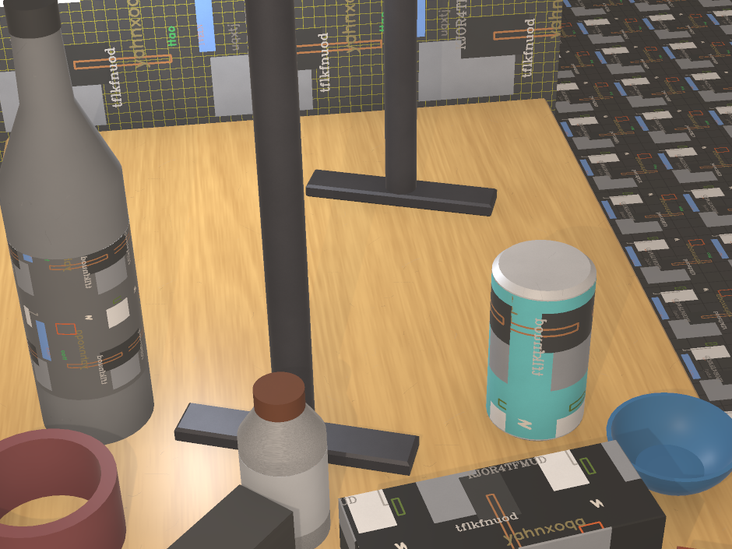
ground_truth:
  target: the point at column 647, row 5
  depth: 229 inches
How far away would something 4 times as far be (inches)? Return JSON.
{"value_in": 916}

